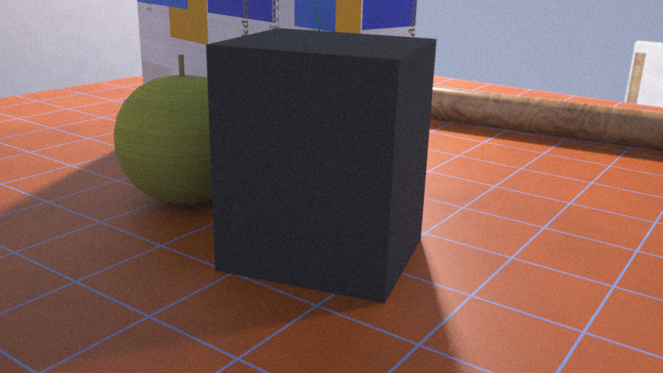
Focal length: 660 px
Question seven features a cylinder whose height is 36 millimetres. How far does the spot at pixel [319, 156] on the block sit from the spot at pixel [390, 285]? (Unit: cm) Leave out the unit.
5.6

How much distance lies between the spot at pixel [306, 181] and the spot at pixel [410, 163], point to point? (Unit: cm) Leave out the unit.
4.1

